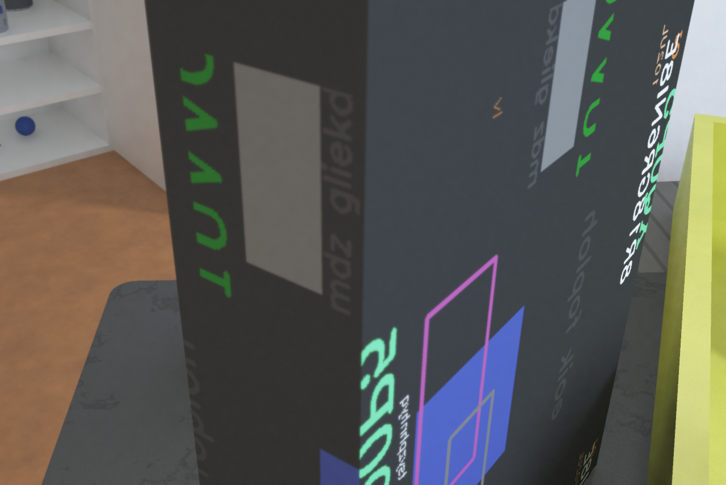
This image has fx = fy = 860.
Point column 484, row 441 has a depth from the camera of 10.1 inches.
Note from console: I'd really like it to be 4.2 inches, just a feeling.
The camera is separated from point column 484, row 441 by 10.1 inches.
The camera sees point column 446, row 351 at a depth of 8.3 inches.
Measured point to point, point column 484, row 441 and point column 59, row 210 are 69.9 inches apart.
